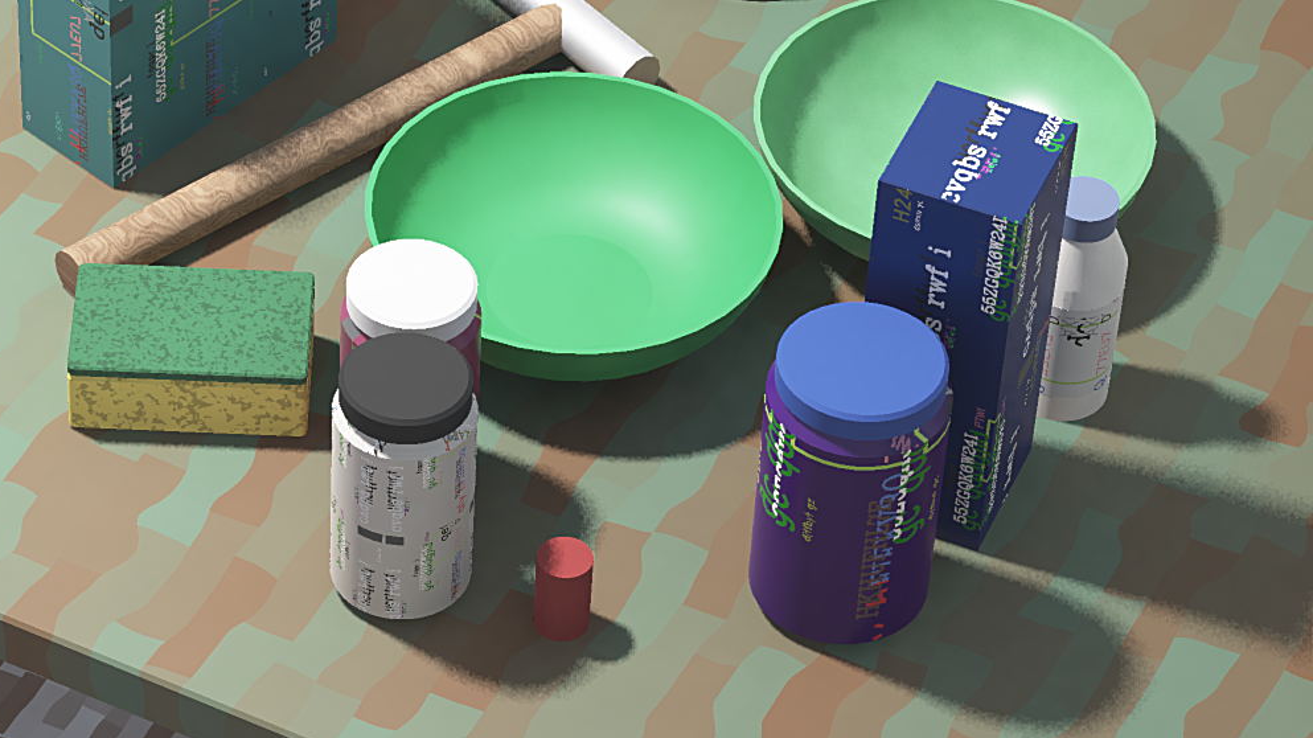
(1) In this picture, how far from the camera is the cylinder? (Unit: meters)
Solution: 2.32
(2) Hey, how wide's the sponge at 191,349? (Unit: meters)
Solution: 0.08
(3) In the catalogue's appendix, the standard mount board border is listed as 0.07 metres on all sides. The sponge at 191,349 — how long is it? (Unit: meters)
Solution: 0.11
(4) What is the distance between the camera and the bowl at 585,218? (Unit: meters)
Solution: 2.53
